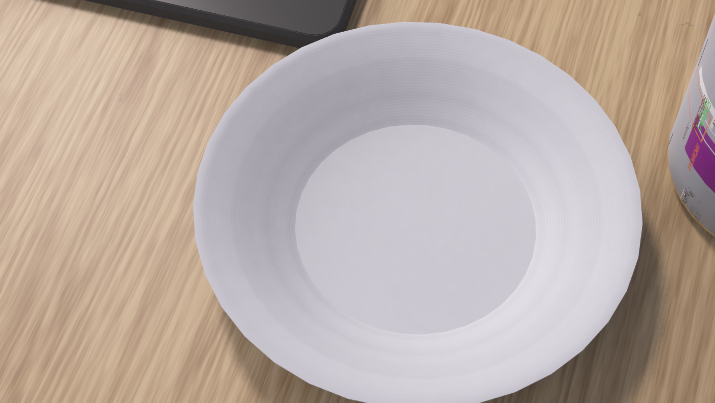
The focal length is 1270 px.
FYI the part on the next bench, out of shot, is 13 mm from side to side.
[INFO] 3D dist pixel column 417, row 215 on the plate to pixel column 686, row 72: 114 mm
